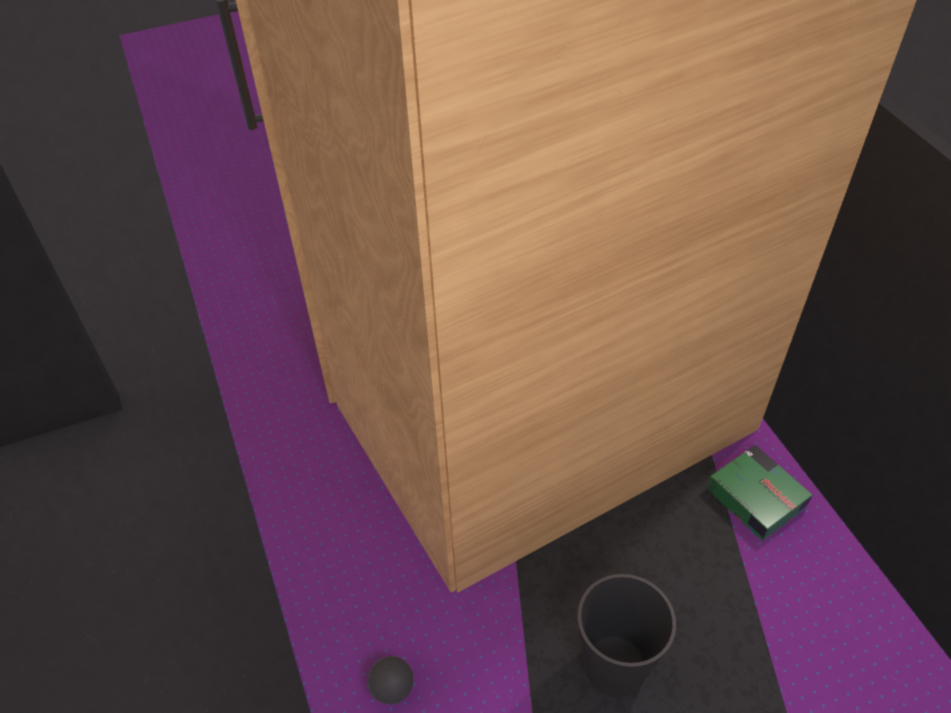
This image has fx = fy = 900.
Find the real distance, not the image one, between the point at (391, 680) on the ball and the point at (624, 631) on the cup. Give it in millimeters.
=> 228 mm.
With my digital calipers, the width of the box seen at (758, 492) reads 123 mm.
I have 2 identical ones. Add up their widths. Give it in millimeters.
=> 246 mm.
